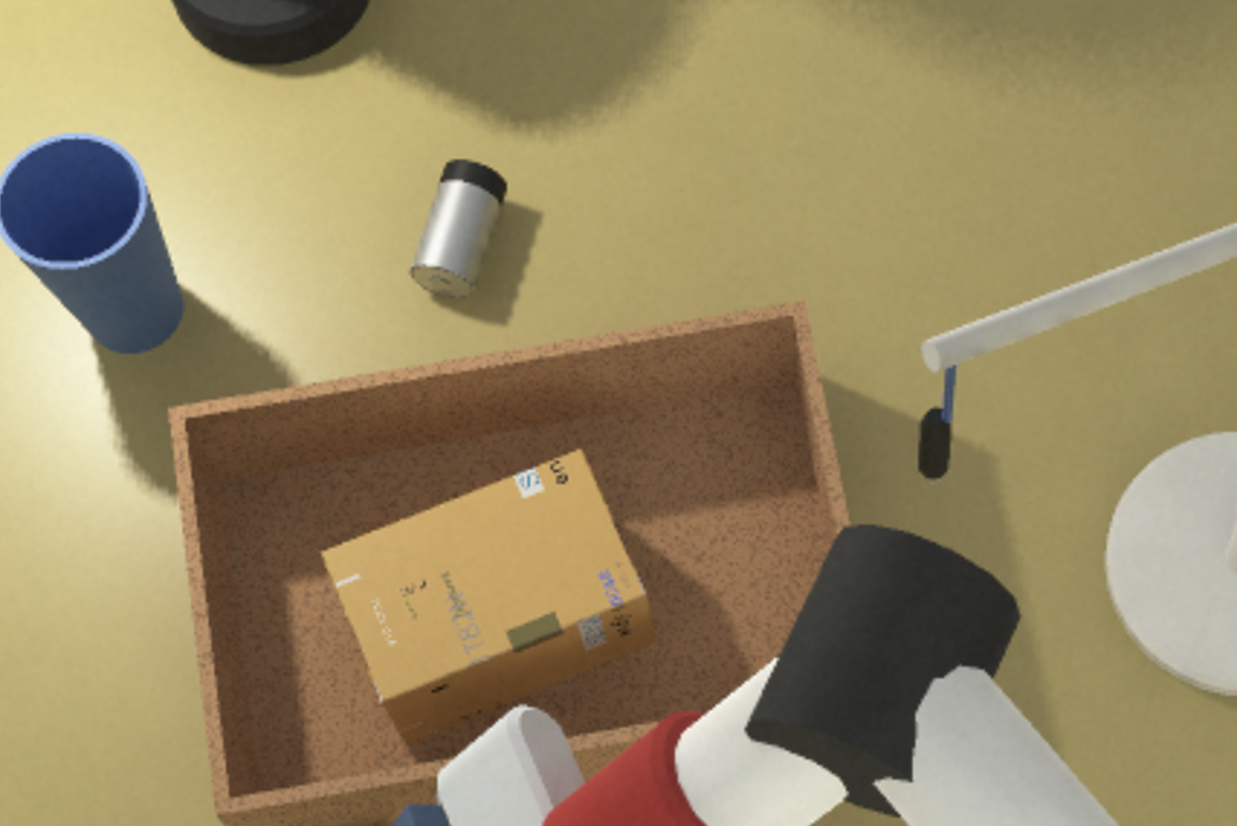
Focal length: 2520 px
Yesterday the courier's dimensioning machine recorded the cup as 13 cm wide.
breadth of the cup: 13 cm.
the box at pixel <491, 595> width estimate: 15.3 cm.
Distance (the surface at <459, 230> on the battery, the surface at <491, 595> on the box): 25.6 cm.
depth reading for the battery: 150.5 cm.
